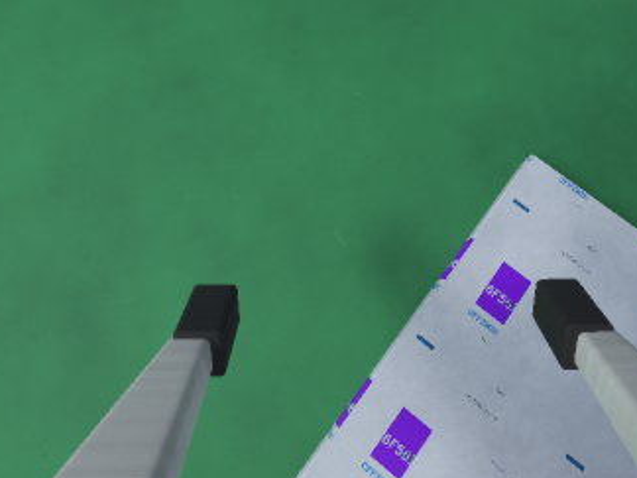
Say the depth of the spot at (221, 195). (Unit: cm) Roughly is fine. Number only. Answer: 21
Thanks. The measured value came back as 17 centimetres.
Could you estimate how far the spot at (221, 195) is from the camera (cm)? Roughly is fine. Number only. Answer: 17
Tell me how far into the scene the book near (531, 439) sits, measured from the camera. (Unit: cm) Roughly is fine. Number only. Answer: 15
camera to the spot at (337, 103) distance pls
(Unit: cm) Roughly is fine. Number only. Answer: 17
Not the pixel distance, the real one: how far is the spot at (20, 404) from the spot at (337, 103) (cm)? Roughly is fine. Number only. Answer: 12
